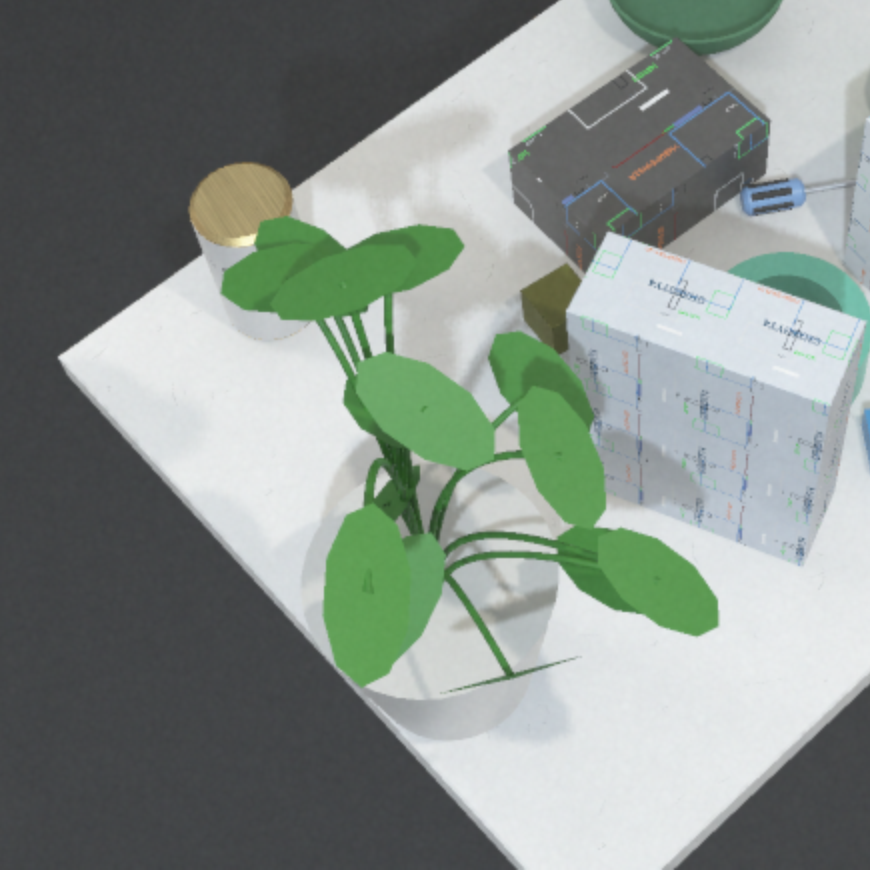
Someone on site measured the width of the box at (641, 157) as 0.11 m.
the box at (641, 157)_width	0.11 m
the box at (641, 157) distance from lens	1.21 m
